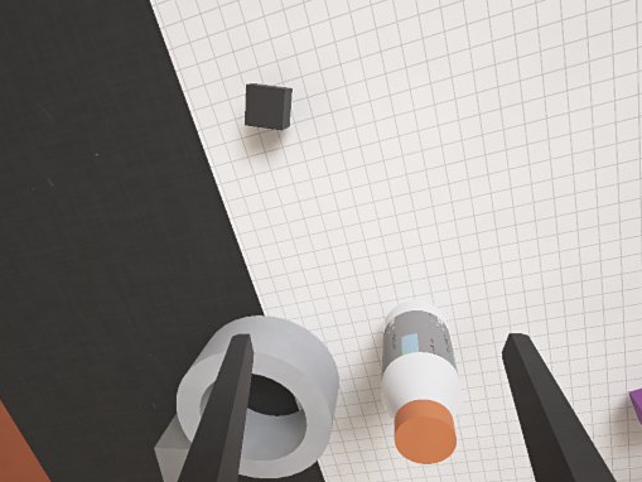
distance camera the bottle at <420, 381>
about 0.23 meters

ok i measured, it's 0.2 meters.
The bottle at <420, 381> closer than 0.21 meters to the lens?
yes

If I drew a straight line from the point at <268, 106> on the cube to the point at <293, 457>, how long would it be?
about 0.2 meters

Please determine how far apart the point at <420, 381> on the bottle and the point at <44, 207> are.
about 0.25 meters

